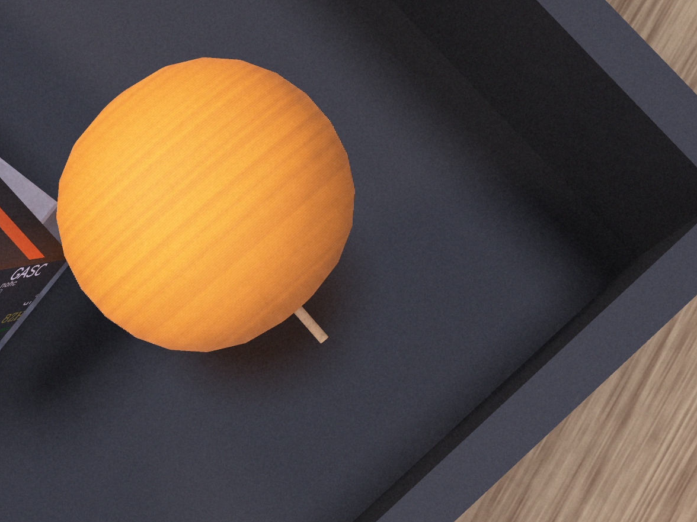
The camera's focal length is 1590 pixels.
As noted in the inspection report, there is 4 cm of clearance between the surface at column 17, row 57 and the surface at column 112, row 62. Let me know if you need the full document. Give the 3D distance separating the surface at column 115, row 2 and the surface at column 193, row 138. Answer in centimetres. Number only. 21.6
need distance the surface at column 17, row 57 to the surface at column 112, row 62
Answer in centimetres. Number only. 4
